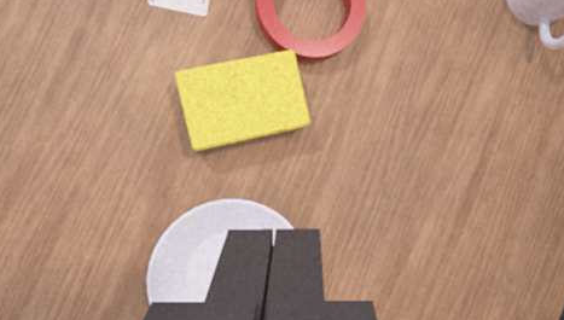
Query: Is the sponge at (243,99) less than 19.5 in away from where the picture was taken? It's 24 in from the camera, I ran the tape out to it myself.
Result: Nope.
